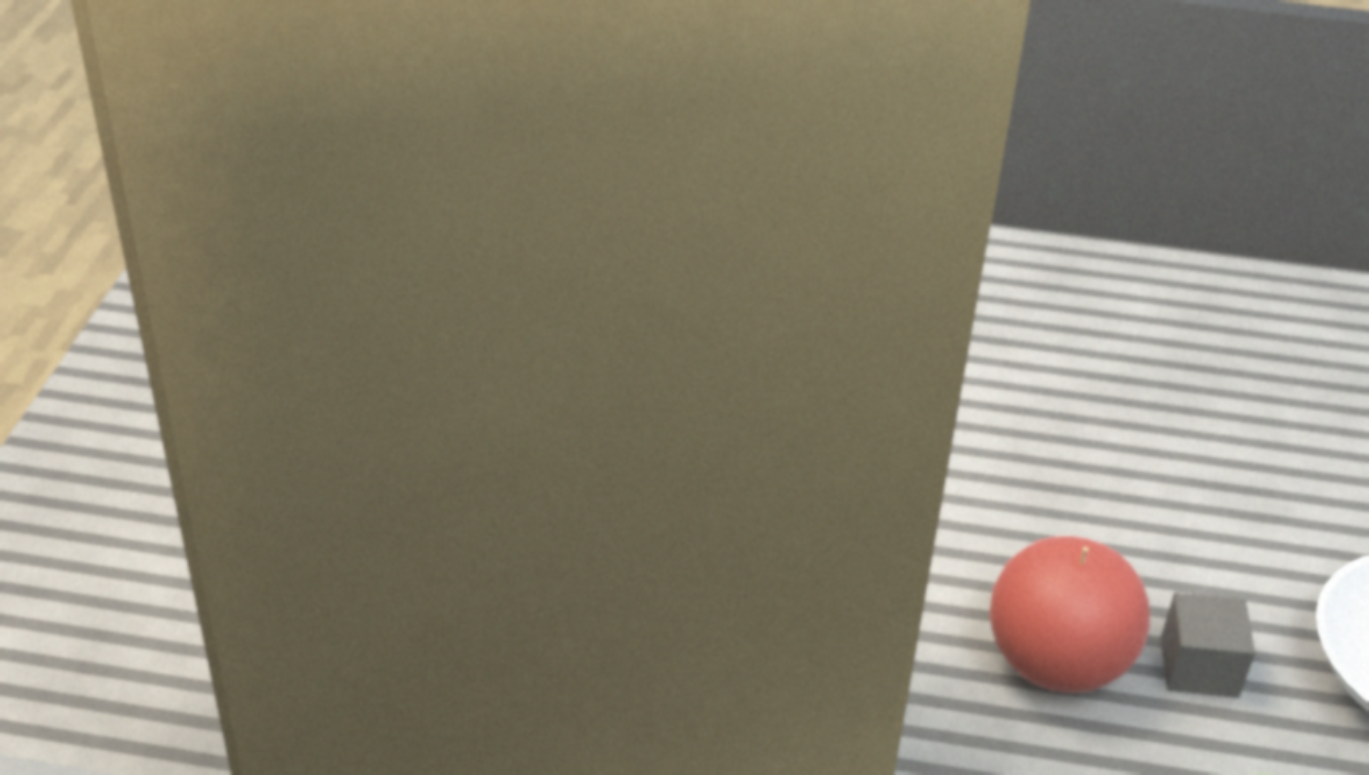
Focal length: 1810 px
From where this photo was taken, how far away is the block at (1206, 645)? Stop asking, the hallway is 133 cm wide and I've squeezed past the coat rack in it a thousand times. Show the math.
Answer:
Real span ~ 5.0 cm
Opposite edges: (1160, 640), (1254, 650)
Apparent span = sqrt((1254 - 1160)**2 + (650 - 640)**2) = 95 px
Depth = focal length * real span / apparent span = 1810 * 5.0 / 95 = 95.3 cm
